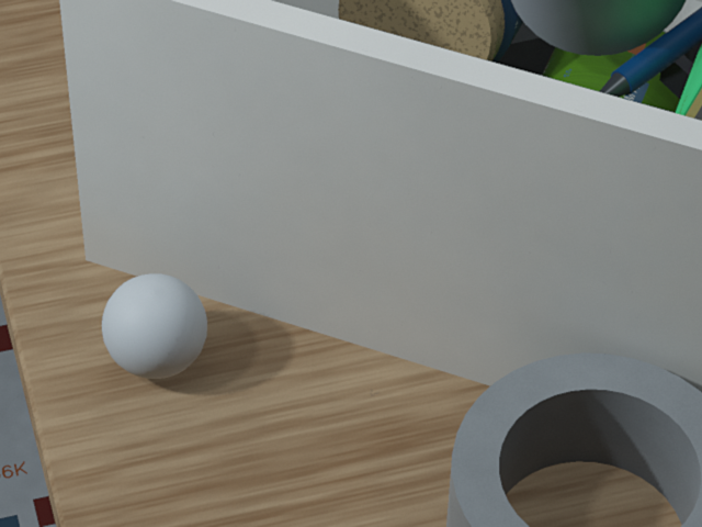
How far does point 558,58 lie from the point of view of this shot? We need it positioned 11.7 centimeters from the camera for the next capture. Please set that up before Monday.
107.3 centimeters.

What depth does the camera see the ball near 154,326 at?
100 centimeters.

